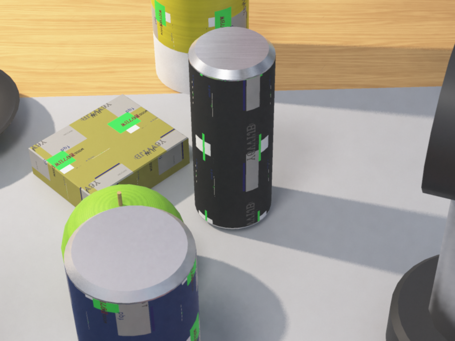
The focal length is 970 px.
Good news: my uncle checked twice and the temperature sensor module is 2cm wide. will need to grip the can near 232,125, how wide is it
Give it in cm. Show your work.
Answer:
Depth ~ 61.4 cm
Edge pixels: (191, 129), (273, 126)
Apparent span = sqrt((273 - 191)**2 + (129 - 126)**2) = 82 px
Real span = depth * apparent span / focal length = 61.4 * 82 / 970 = 5.2 cm
